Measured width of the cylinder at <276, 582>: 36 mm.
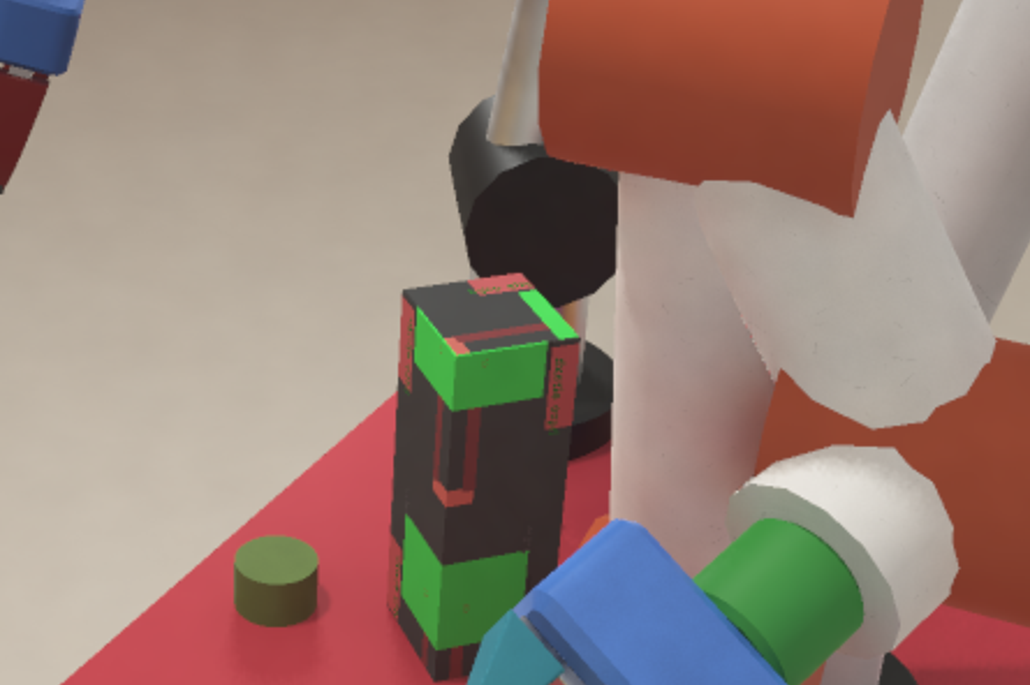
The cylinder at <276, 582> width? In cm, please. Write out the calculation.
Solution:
Physical span ≈ 3.6 cm, as given
There's nothing to calculate: the width is 3.6 cm.
